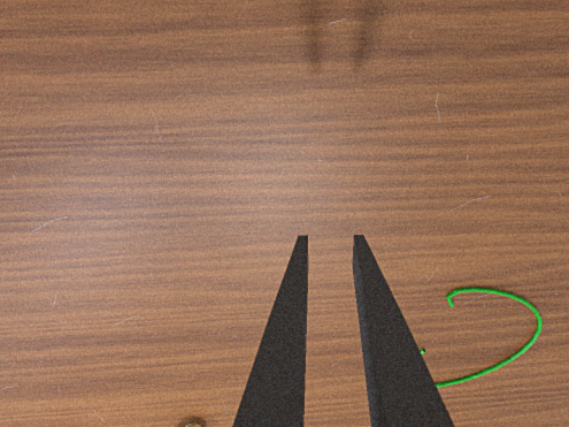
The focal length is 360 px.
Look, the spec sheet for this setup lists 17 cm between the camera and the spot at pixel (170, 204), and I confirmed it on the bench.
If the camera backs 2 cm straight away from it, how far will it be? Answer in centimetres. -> That comes to 19 cm.
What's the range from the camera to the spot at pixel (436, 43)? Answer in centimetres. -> It's 12.6 cm away.
